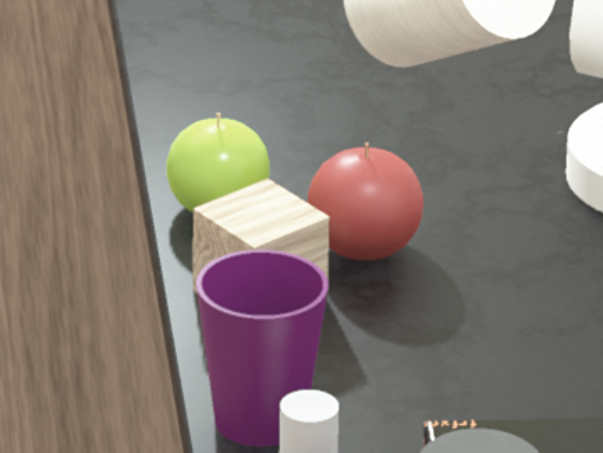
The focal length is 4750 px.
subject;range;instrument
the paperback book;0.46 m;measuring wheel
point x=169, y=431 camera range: 4.12 m
